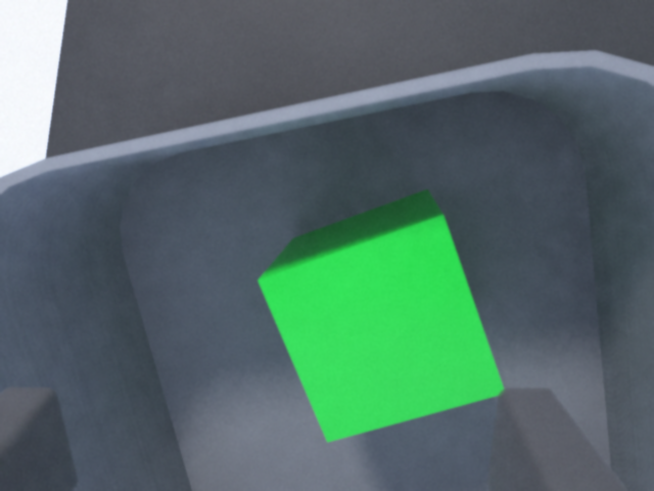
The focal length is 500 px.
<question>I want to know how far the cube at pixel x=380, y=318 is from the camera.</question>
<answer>13.9 cm</answer>
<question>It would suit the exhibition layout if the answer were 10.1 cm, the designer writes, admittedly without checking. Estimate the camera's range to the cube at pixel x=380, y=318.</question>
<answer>13.9 cm</answer>
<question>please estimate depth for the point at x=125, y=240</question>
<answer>20.1 cm</answer>
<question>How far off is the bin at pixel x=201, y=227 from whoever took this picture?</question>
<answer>19.6 cm</answer>
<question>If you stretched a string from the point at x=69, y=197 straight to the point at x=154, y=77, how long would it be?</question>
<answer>6 cm</answer>
